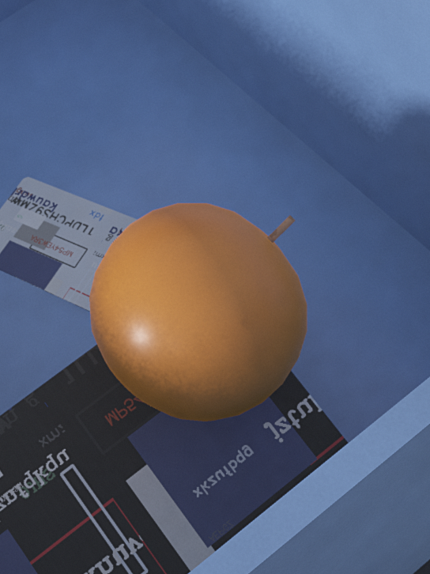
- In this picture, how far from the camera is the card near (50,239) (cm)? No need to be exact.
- 41 centimetres
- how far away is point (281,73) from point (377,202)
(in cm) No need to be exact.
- 8 centimetres
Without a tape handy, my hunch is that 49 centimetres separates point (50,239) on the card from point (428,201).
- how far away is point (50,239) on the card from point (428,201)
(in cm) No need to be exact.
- 19 centimetres
